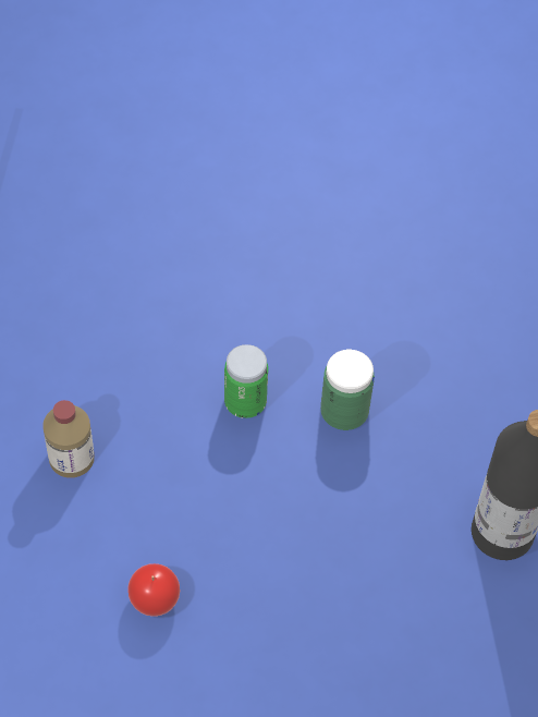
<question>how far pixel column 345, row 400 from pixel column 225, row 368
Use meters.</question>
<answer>0.17 metres.</answer>
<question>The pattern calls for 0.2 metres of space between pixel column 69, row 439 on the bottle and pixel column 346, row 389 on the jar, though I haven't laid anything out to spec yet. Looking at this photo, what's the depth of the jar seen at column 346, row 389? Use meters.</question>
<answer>2.26 metres.</answer>
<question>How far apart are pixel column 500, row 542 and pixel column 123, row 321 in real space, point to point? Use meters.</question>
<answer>0.65 metres.</answer>
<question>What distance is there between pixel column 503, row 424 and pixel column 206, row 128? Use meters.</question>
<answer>0.7 metres.</answer>
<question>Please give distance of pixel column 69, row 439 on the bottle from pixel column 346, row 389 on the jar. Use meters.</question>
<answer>0.39 metres.</answer>
